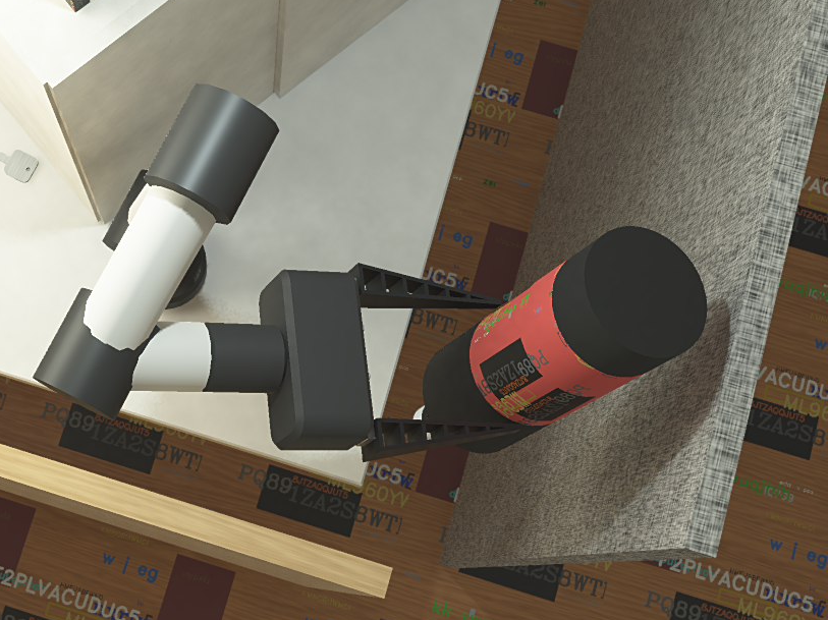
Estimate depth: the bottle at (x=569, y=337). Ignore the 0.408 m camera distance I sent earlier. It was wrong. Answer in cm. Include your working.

Physical size ≈ 8.4 cm
Endpoints: (520, 293), (594, 399)
Size in pixels = √((594 - 520)² + (399 - 293)²) = 129 px
Focal length ≈ 1560 px
Depth = focal length · physical size / size in pixels = 1560 · 8.4 / 129 = 101.6 cm
